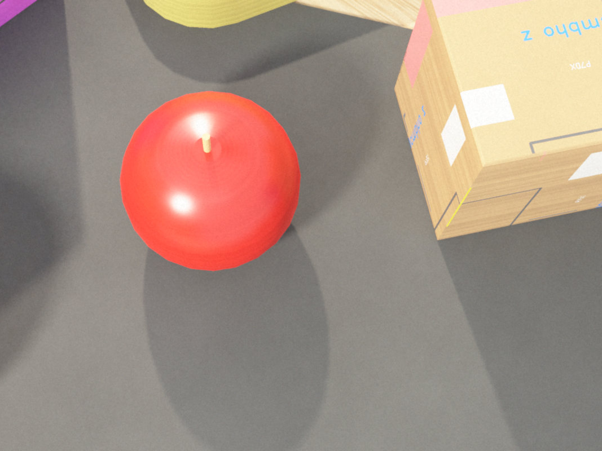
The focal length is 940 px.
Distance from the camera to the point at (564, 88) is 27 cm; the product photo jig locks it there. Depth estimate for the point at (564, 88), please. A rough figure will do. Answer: 27 cm.
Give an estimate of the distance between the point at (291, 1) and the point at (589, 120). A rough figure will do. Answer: Around 13 cm.
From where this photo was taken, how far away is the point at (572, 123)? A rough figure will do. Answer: Around 27 cm.
